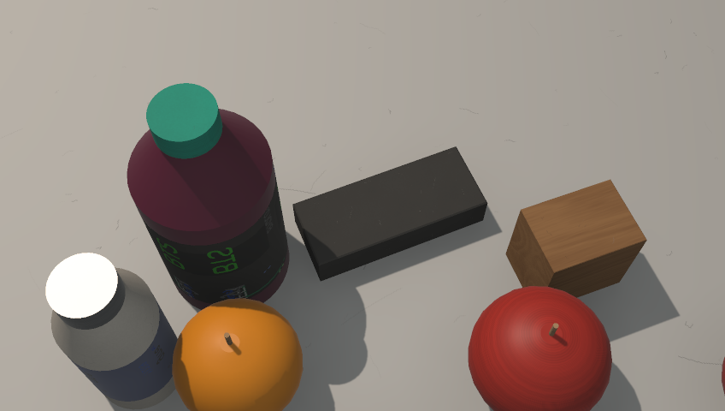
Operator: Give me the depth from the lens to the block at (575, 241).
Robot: roughly 419 mm
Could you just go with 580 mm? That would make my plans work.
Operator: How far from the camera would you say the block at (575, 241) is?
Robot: roughly 419 mm
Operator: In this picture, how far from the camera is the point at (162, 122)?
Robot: roughly 346 mm
